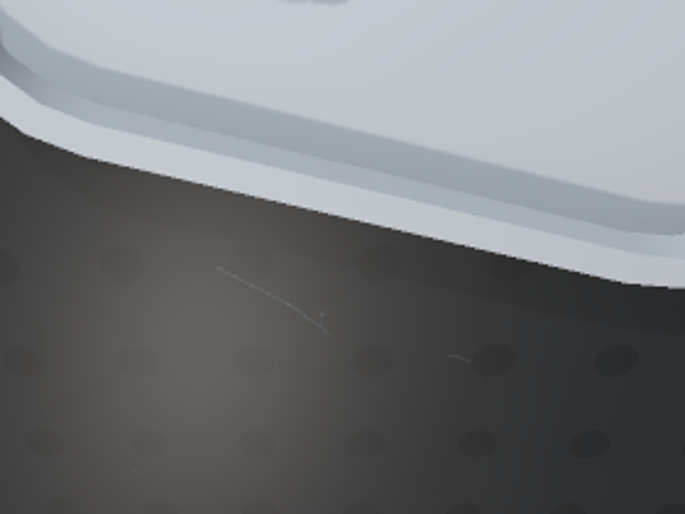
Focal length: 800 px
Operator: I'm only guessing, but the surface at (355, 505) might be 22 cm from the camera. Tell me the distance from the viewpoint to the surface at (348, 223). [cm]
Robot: 19
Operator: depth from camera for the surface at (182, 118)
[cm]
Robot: 17
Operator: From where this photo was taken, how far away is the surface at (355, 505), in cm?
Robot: 25
